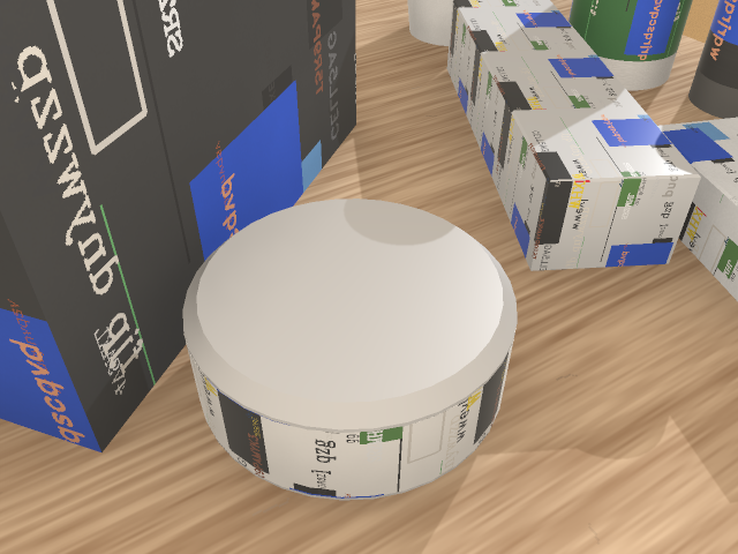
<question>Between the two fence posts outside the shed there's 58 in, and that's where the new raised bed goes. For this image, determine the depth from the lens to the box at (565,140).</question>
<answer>8.9 in.</answer>
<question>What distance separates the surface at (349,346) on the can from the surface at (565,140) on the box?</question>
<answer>4.6 in.</answer>
